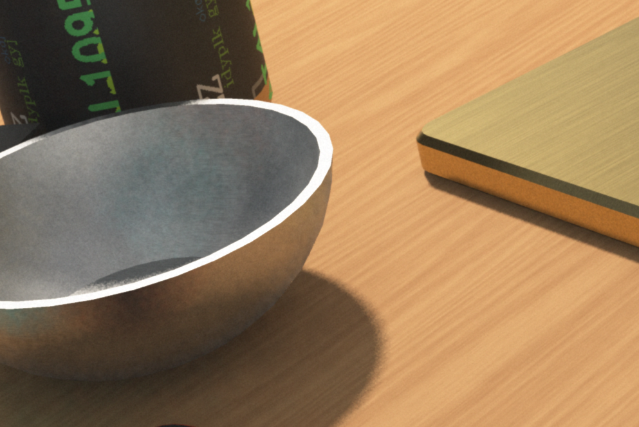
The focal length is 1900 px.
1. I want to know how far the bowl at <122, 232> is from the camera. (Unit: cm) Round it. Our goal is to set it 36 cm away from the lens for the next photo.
49 cm
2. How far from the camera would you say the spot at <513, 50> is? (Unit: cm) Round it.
58 cm
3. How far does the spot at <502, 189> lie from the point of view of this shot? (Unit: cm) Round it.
48 cm
